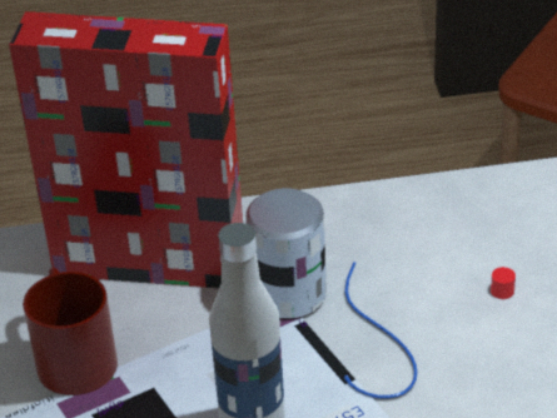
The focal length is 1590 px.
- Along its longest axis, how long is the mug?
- The longest visible dimension of the mug is 0.11 meters.
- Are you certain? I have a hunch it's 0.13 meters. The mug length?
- The longest visible dimension of the mug is 0.11 meters.
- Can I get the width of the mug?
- The span of the mug from edge to edge is 0.07 meters.
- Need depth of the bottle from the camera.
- The range from the camera to the bottle is 1.34 meters.
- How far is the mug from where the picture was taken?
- Relative to the camera, the mug sits at a depth of 1.44 meters.
